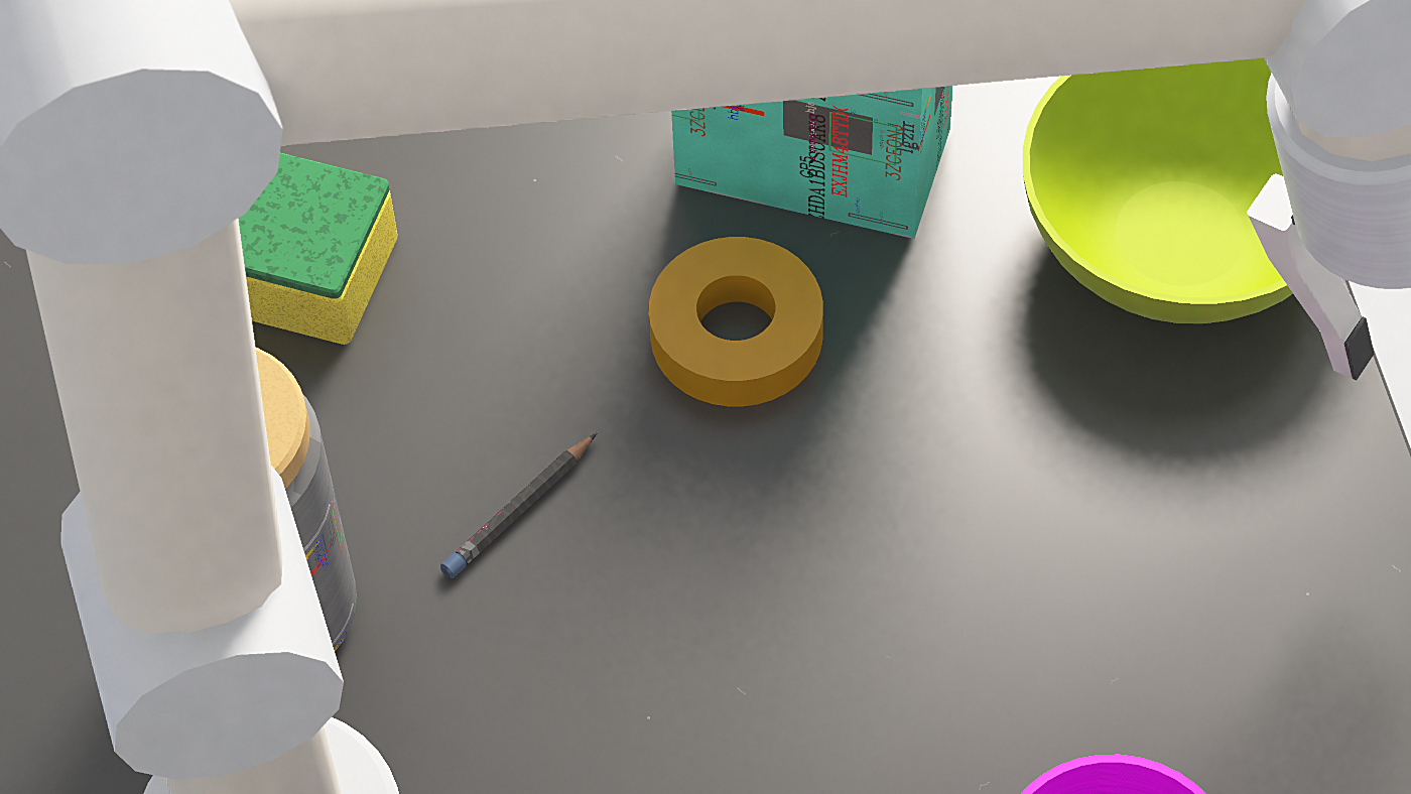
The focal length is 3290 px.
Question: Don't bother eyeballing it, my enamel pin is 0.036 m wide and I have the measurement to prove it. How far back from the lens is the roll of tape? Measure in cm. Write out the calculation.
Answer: True size ≈ 6.9 cm
Opposite edges: (649, 321), (821, 321)
Apparent size = 821 - 649 = 172 px
Distance from the camera = focal length × true size / apparent size = 3290 × 6.9 / 172 = 132.0 cm
